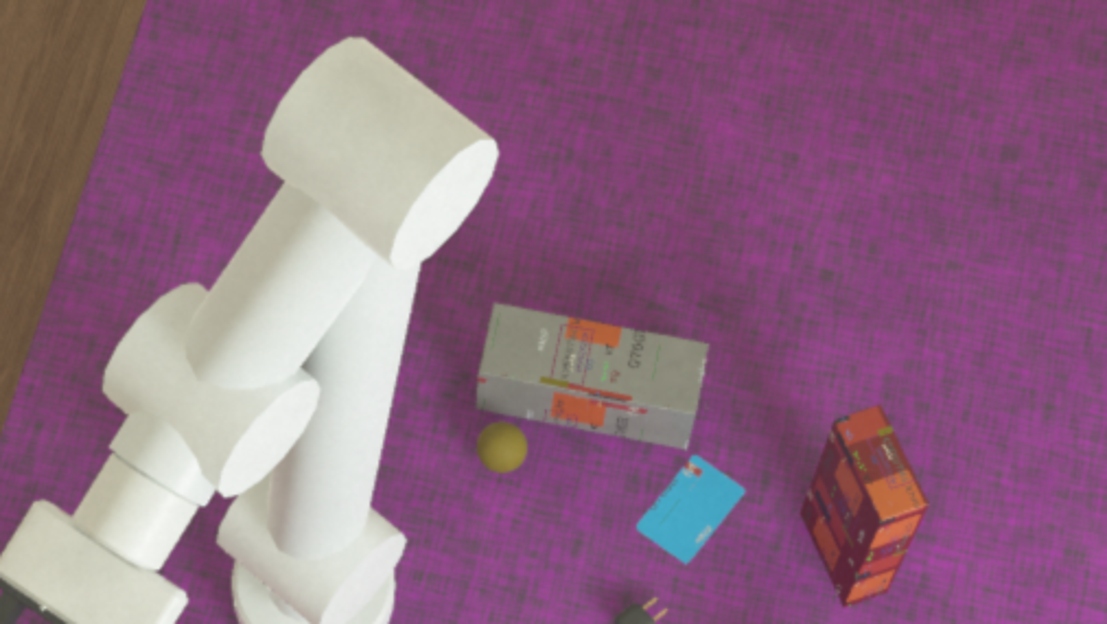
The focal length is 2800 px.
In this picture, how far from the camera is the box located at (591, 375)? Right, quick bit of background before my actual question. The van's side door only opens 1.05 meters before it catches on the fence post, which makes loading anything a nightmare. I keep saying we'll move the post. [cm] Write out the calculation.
True span ~ 9.3 cm
Edge pixels: (580, 429), (600, 323)
Span in the image = sqrt((600 - 580)**2 + (429 - 323)**2) = 108 px
Depth = focal length * true span / span in the image = 2800 * 9.3 / 108 = 241.1 cm
